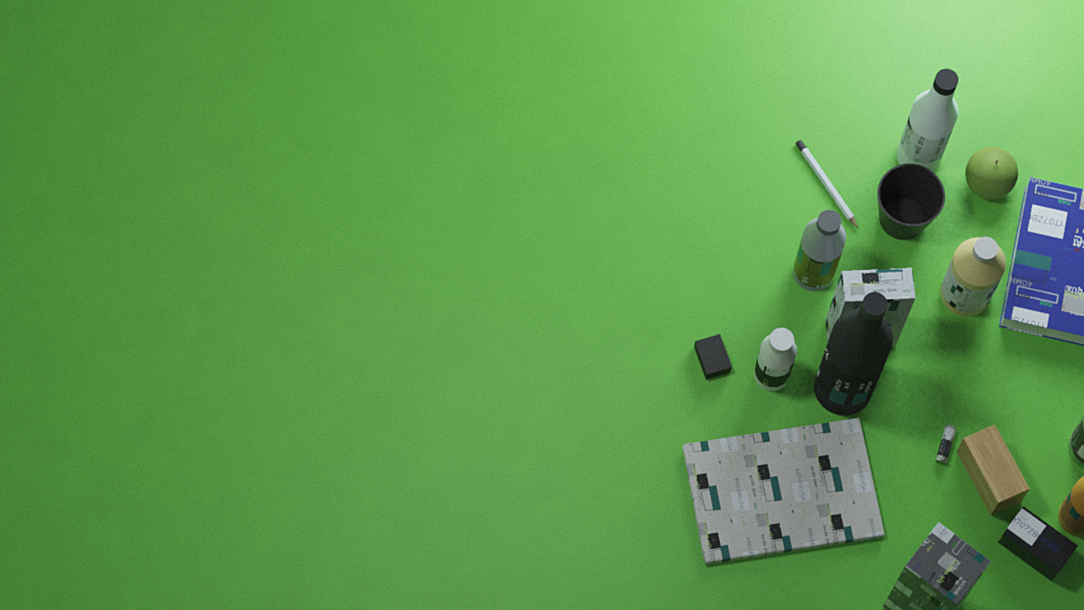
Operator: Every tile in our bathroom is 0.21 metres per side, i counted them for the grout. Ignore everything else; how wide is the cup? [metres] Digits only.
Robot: 0.1
